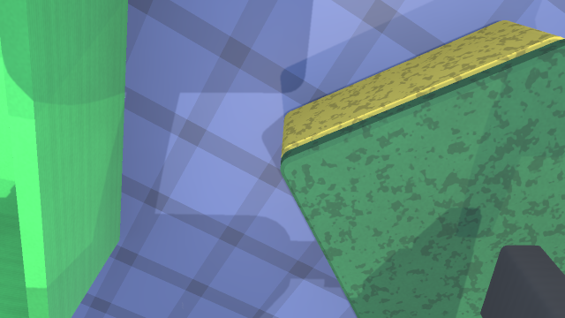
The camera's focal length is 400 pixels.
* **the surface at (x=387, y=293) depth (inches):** 4.5
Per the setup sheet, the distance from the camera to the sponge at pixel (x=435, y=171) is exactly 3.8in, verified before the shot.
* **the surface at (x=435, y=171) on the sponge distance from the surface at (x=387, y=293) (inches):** 1.6
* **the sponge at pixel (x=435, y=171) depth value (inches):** 3.8
